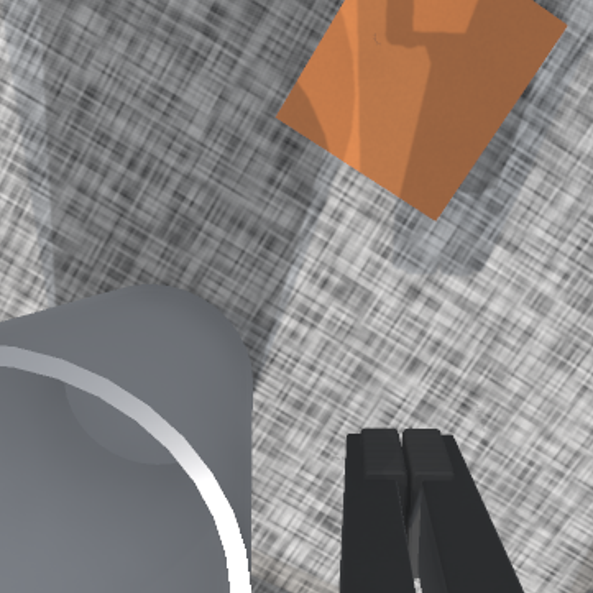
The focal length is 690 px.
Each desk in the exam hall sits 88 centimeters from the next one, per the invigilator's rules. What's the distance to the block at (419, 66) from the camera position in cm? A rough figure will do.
13 centimeters
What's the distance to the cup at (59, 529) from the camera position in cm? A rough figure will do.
16 centimeters
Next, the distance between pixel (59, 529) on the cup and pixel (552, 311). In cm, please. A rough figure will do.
13 centimeters
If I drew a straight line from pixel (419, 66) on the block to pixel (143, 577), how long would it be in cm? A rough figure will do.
12 centimeters
